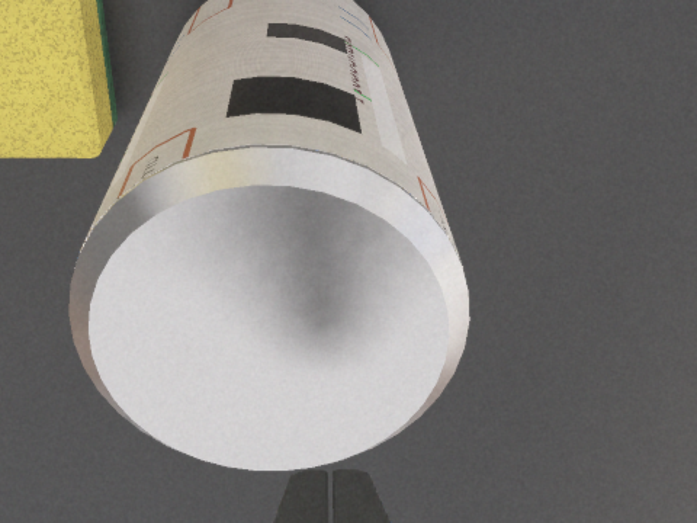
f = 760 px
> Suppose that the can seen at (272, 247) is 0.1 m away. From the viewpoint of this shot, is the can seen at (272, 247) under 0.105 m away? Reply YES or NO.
YES
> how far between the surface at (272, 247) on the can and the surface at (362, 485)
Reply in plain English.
0.033 m
